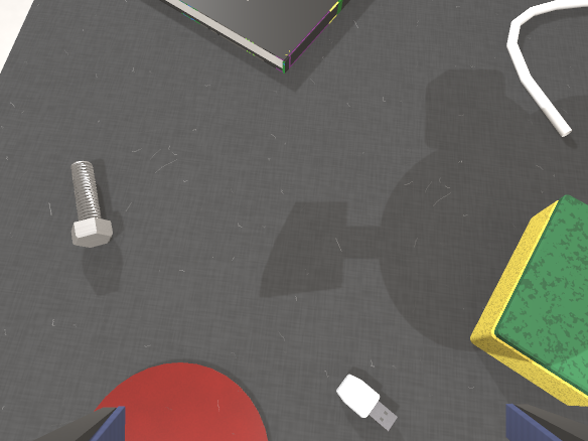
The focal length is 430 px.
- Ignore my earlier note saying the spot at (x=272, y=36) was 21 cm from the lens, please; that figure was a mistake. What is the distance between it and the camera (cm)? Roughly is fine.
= 29
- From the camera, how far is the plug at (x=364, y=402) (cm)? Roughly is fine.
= 21
